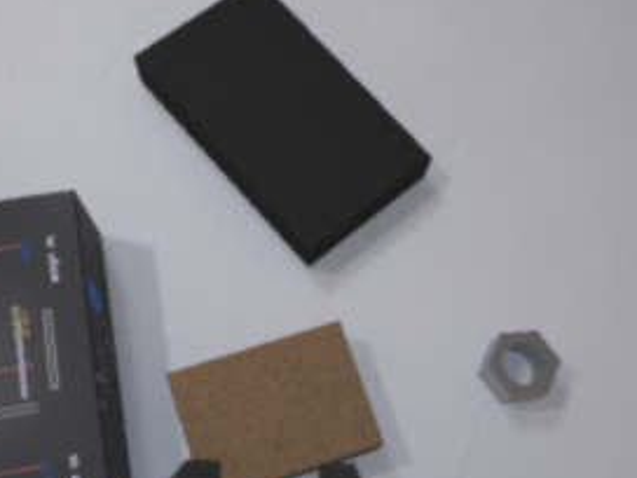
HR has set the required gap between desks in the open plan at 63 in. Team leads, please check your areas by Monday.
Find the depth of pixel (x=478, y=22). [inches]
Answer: 16
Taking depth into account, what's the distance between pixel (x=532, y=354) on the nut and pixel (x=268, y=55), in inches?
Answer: 8
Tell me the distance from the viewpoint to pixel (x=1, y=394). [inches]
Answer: 10
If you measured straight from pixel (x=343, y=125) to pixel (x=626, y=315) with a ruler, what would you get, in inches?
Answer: 7
